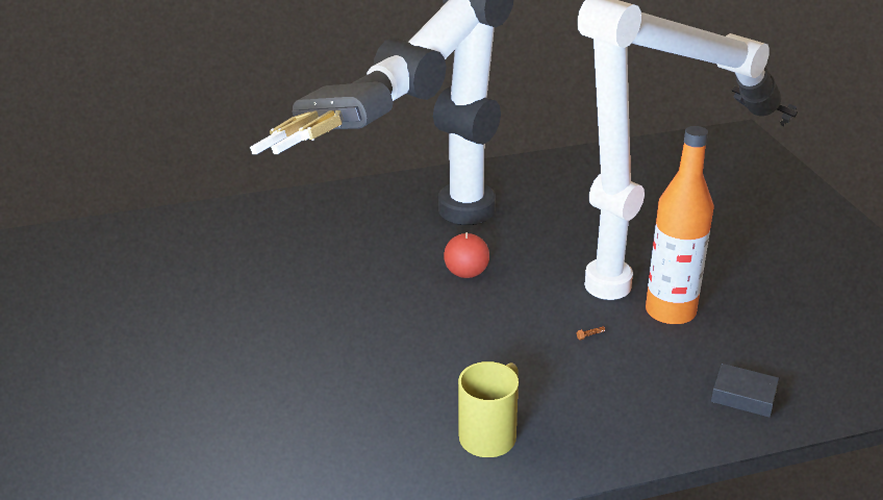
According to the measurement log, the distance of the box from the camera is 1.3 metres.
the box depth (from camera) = 1.3 metres
